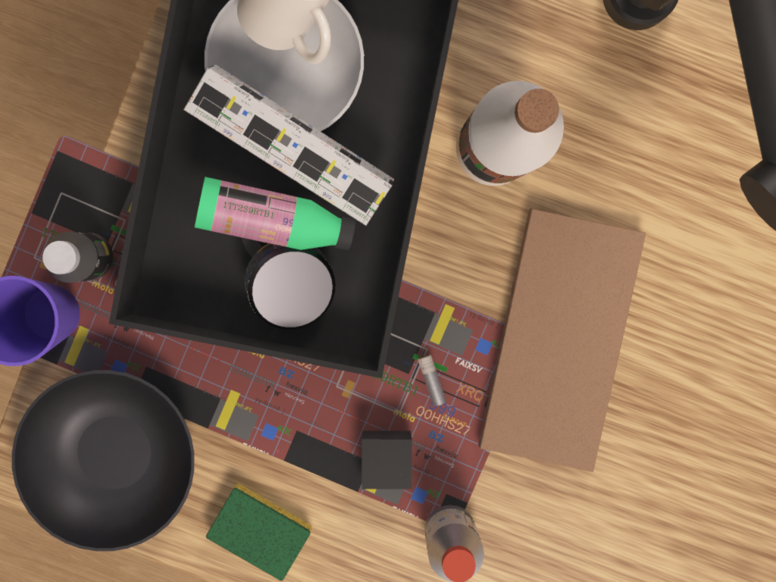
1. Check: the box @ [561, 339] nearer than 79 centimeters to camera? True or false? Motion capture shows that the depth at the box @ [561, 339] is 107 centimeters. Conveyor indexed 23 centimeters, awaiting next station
False.
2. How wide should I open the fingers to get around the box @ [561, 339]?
12 centimeters.
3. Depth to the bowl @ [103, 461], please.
109 centimeters.
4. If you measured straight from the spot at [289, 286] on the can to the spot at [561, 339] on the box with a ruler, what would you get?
27 centimeters.
